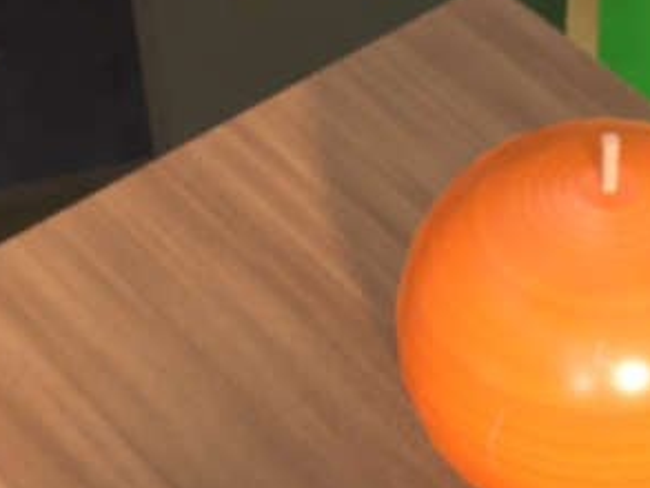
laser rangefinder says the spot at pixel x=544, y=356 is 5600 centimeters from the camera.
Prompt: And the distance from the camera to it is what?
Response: It looks closer to 36.8 centimeters, so I'd double-check that 5600 centimeters.

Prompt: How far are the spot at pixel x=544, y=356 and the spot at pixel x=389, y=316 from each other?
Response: 8.1 centimeters

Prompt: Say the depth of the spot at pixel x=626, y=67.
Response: 144.7 centimeters

